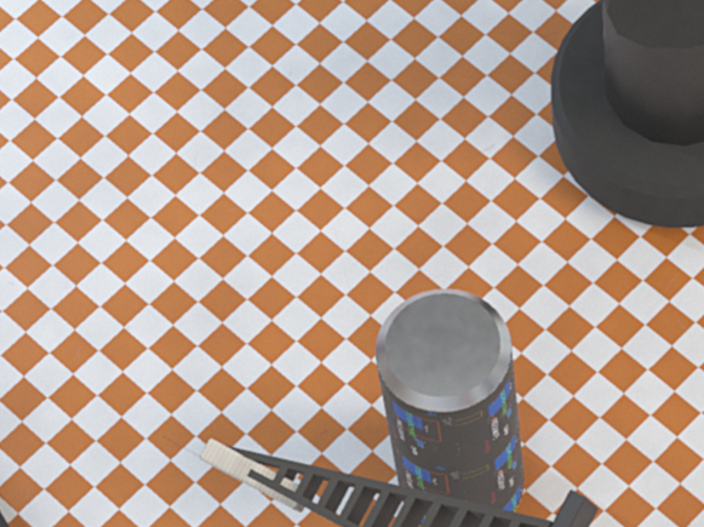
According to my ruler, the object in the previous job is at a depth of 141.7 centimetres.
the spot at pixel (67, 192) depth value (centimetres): 146.5
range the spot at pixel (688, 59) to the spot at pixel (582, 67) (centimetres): 9.4
